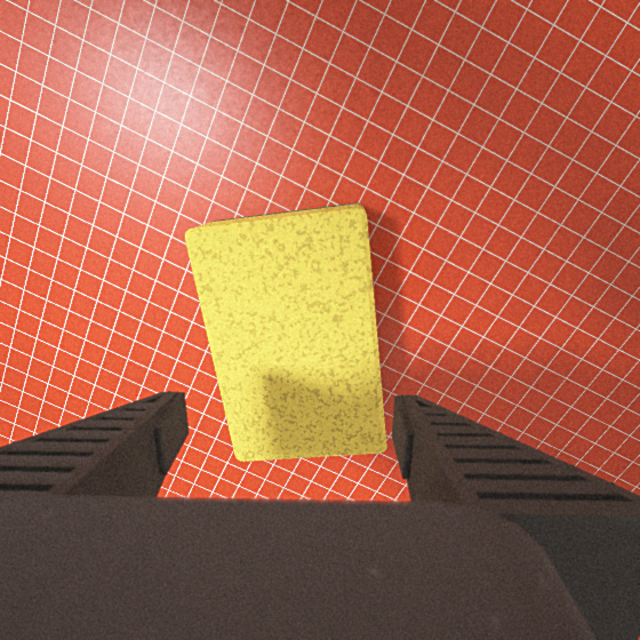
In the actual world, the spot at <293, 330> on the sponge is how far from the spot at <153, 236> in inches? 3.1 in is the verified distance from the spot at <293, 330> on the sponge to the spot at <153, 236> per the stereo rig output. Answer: 3.1
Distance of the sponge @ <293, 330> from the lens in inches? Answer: 6.3
